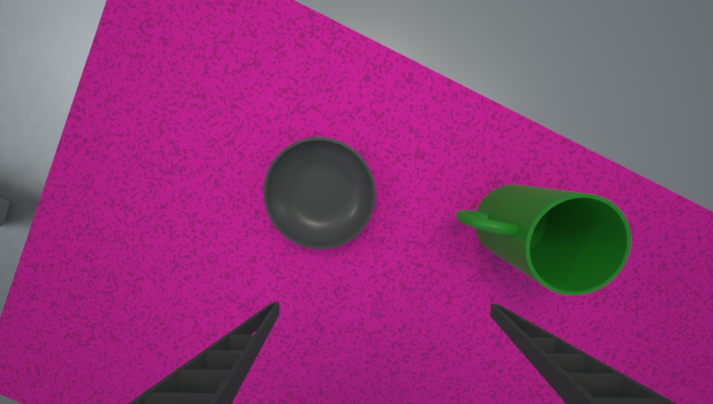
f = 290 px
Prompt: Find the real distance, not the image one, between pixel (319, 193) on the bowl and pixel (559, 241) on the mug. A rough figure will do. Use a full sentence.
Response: As the crow flies, pixel (319, 193) on the bowl to pixel (559, 241) on the mug is 24 cm.

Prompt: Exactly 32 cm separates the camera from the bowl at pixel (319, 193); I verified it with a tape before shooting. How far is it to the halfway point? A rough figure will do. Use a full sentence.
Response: That would be 16 cm.

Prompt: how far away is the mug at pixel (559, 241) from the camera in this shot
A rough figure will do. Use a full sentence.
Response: The mug at pixel (559, 241) has a depth from the camera of 30 cm.

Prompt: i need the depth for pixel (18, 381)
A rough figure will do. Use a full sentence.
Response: The distance between the lens and pixel (18, 381) is 36 cm.

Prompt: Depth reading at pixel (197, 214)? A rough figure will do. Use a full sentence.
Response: The camera depth at pixel (197, 214) is 33 cm.

